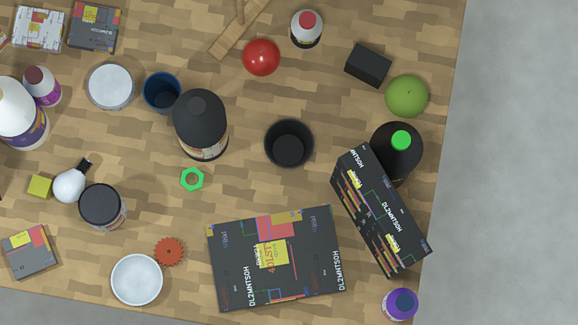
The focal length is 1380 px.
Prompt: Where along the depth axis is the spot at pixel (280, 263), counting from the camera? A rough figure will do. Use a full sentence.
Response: The depth of the spot at pixel (280, 263) is 241 cm.

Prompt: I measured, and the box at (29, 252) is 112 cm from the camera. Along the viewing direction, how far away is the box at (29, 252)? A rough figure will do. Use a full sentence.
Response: Relative to the camera, the box at (29, 252) sits at a depth of 112 cm.

